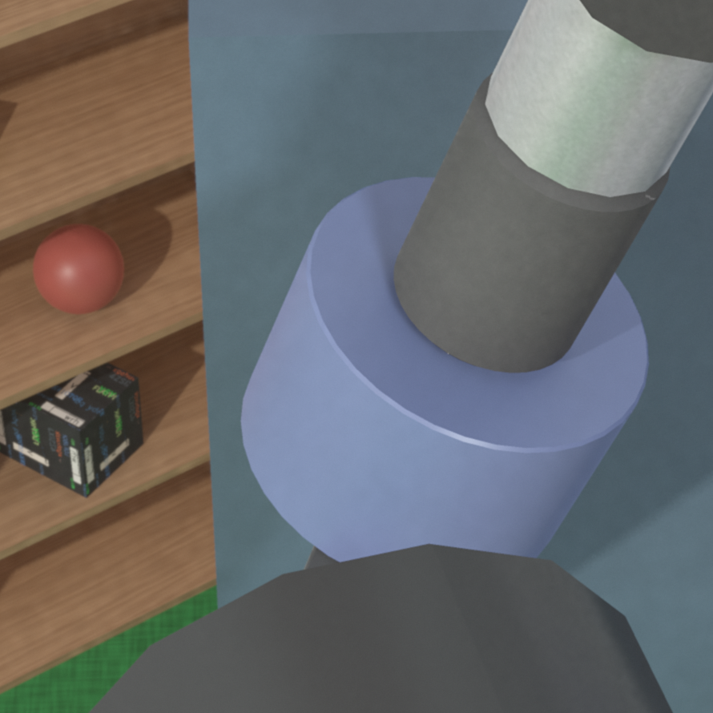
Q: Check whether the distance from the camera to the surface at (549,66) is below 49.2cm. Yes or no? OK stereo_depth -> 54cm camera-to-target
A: no
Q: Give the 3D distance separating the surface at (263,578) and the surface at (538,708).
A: 54.9cm
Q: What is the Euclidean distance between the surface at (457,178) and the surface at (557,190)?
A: 3.1cm
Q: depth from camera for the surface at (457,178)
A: 57.7cm
